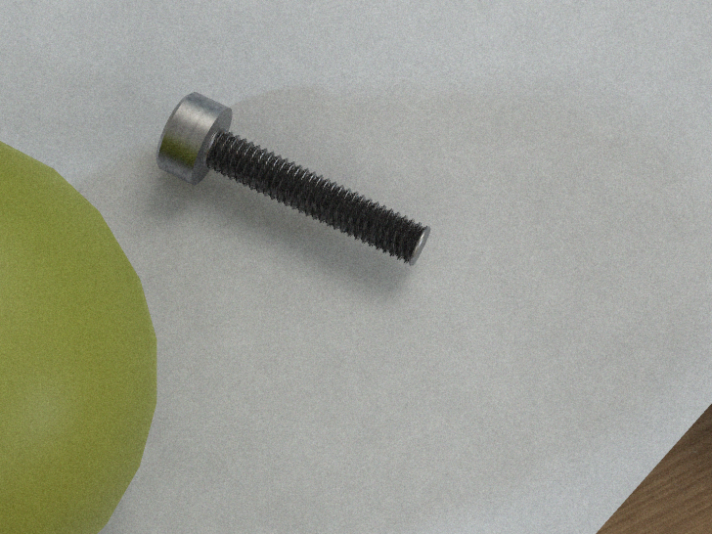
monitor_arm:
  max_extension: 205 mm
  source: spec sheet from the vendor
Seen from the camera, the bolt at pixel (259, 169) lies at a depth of 312 mm.
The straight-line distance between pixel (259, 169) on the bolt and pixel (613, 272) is 66 mm.
